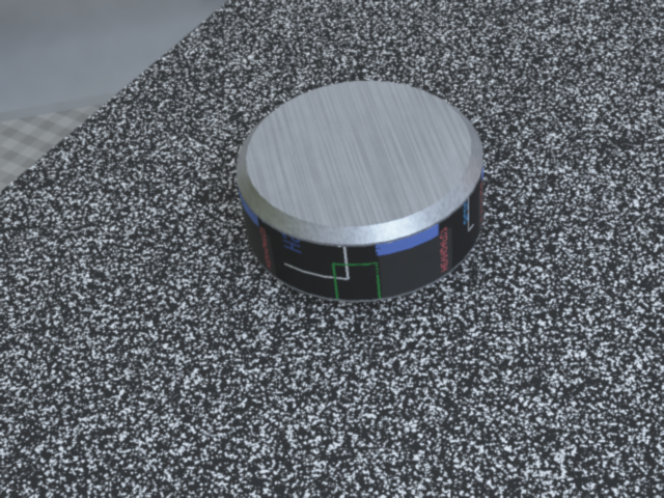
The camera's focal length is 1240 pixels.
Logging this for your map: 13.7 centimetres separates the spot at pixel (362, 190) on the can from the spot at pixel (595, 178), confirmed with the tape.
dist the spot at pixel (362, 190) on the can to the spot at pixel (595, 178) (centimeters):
13.7
